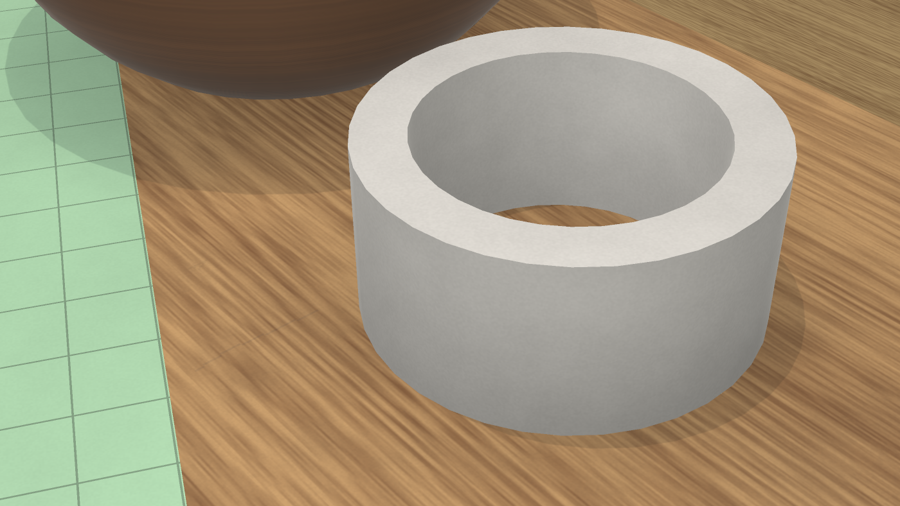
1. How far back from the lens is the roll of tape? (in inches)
10.5
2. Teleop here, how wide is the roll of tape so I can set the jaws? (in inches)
3.8
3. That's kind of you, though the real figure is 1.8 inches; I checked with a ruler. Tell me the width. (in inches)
1.8
